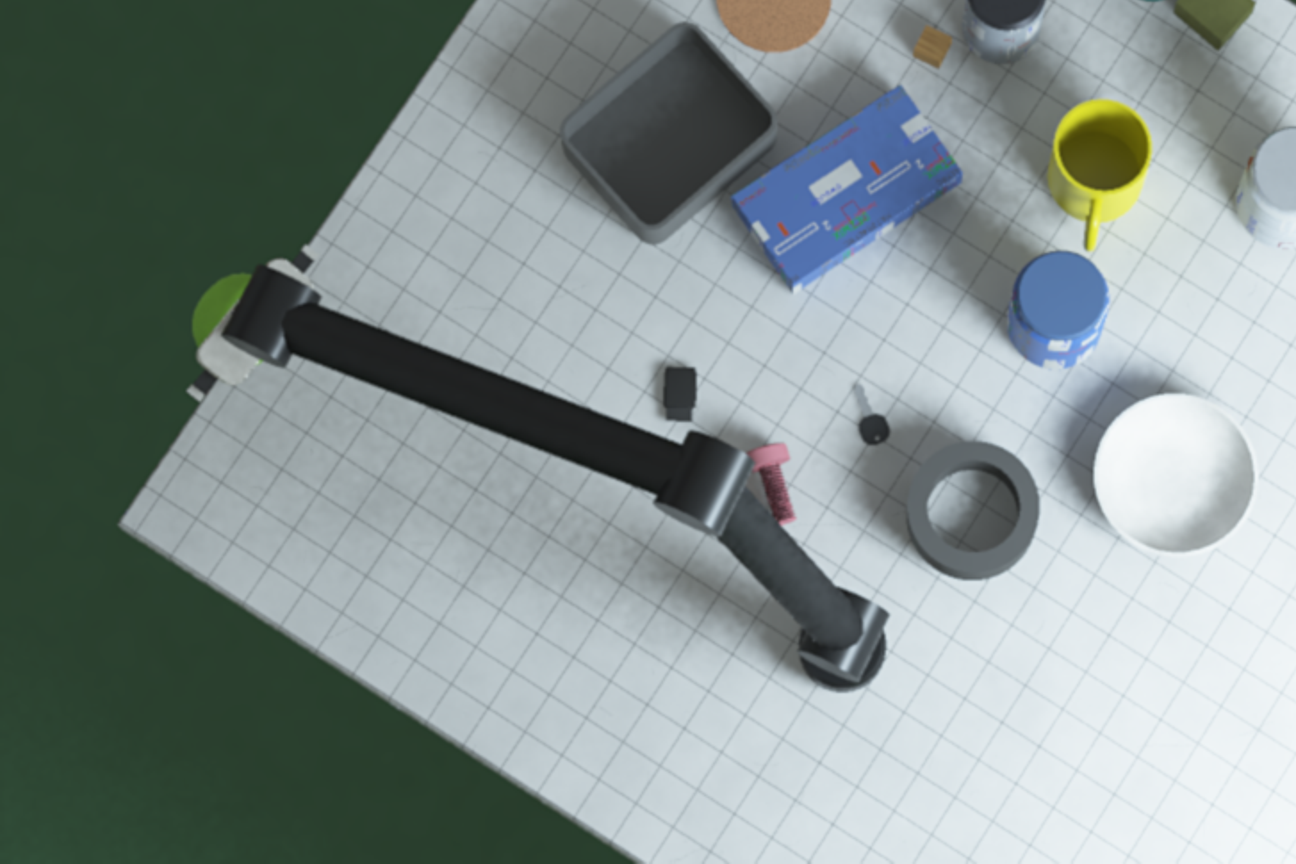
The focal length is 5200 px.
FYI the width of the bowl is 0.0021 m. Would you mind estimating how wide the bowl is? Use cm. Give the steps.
0.0021 m can't be right, so I'll go by the picture.
Distance from the camera ≈ 429.0 cm
Endpoints: (1095, 474), (1257, 474)
Apparent size = 1257 - 1095 = 162 px
Physical size = distance from the camera · apparent size / focal length = 429.0 · 162 / 5200 = 13.4 cm
